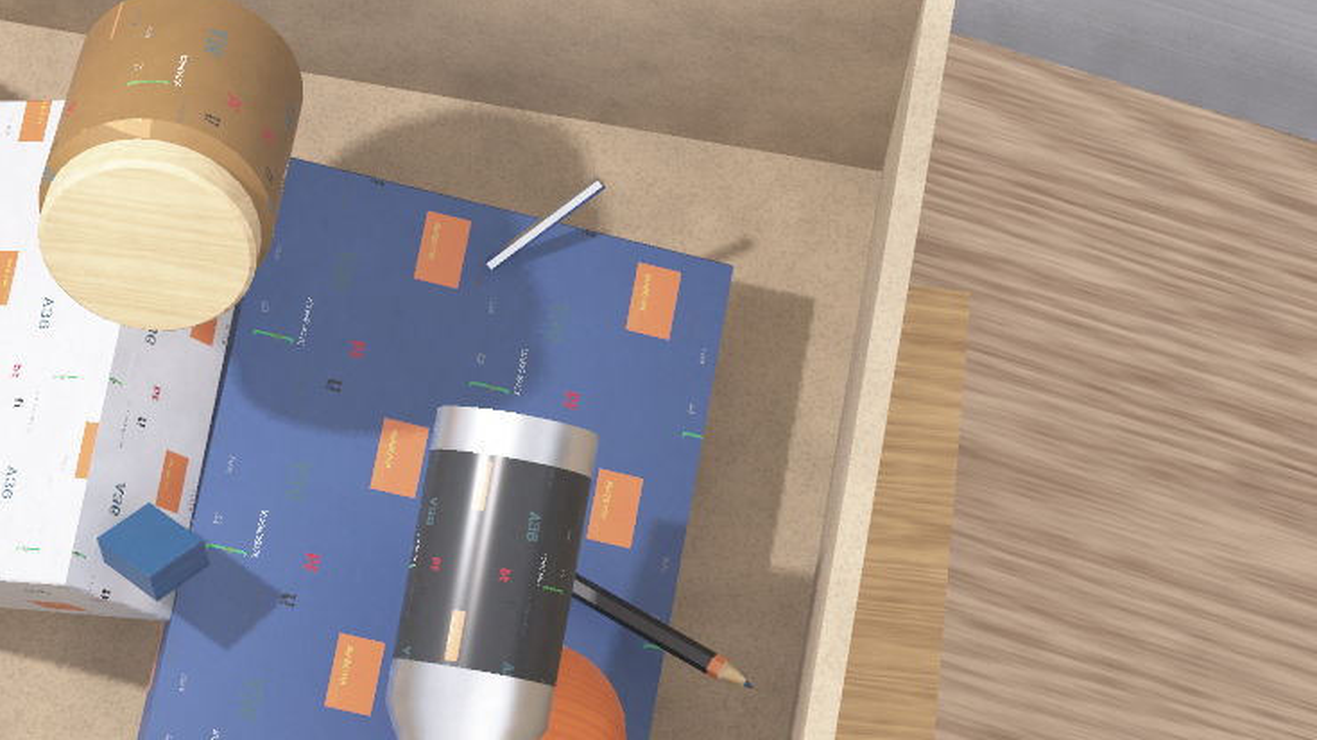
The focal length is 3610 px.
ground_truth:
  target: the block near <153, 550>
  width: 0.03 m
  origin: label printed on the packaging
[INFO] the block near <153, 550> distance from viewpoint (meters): 1.38
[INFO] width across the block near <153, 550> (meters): 0.03
